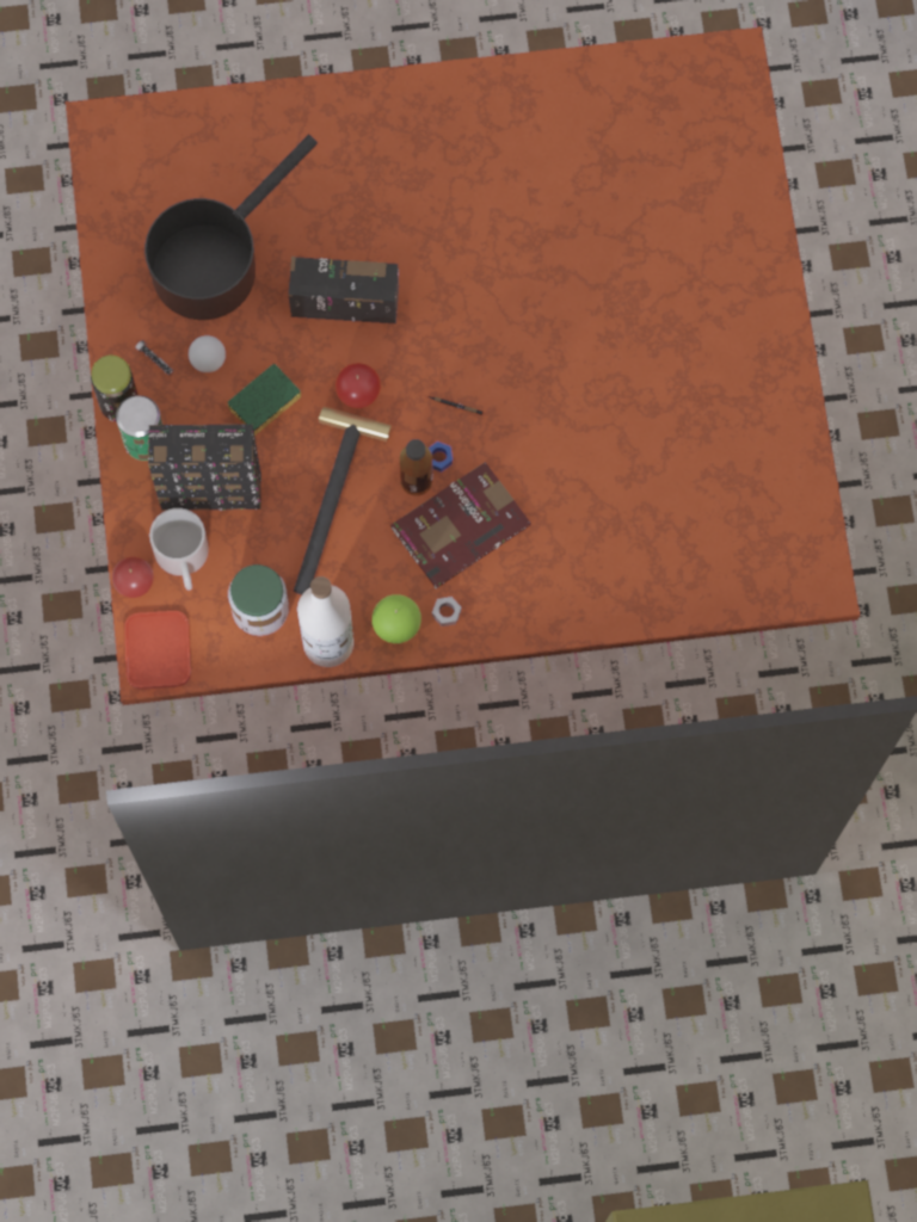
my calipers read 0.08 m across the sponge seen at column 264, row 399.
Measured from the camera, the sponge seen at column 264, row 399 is 5.52 m away.
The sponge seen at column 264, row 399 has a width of 0.08 m.
